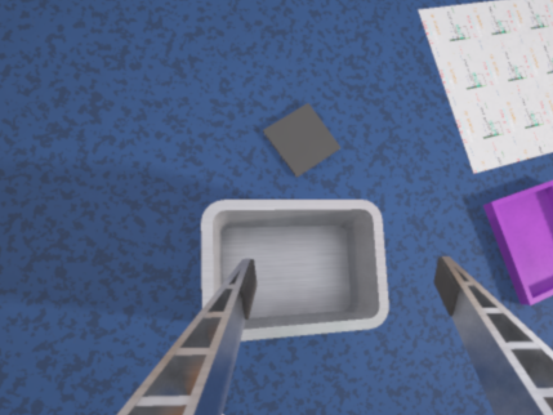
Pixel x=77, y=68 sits 36cm from the camera.
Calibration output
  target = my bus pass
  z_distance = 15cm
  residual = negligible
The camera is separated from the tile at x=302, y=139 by 36cm.
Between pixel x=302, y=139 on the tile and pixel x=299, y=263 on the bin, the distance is 13cm.
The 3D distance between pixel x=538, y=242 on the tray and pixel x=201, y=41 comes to 43cm.
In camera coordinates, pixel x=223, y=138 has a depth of 36cm.
